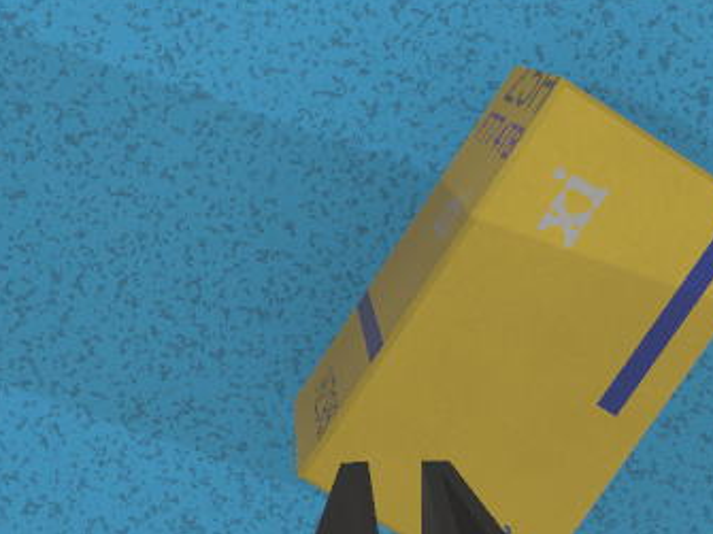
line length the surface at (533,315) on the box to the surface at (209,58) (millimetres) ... 61
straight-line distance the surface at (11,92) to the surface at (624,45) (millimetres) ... 93
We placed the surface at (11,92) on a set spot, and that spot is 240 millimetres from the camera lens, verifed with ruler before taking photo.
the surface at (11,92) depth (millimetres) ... 240
